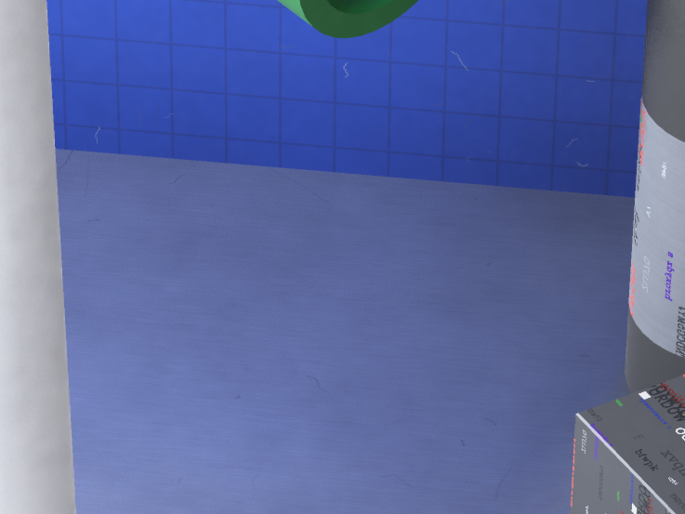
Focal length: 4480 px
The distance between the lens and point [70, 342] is 206 cm.
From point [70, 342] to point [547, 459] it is 23 cm.
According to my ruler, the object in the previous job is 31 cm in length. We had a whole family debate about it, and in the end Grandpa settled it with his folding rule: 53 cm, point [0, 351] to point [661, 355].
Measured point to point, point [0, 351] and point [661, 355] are 53 cm apart.
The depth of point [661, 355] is 199 cm.
